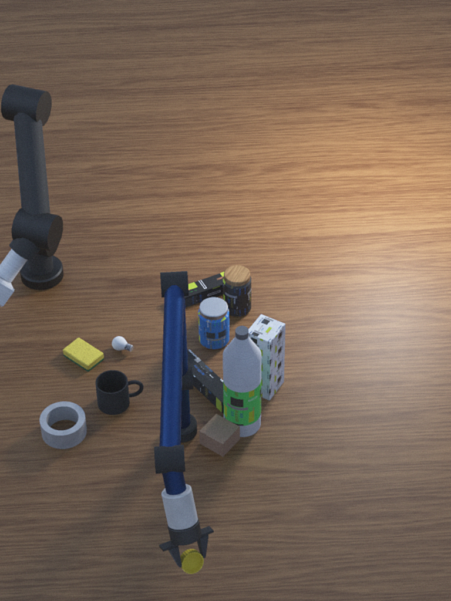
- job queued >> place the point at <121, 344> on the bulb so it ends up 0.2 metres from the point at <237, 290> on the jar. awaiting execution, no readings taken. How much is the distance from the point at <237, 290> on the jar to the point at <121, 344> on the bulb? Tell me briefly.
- Looks like 0.32 metres.
